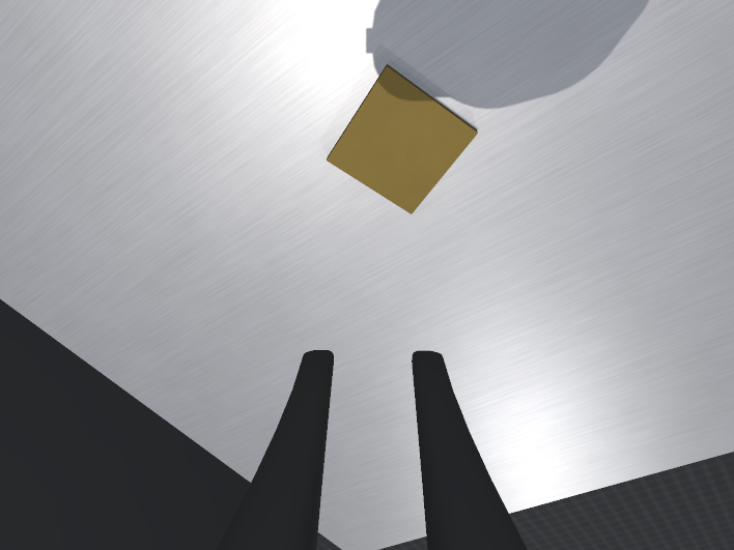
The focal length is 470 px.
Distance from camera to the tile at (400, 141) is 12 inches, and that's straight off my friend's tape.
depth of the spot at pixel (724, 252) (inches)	14
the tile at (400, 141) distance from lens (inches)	12
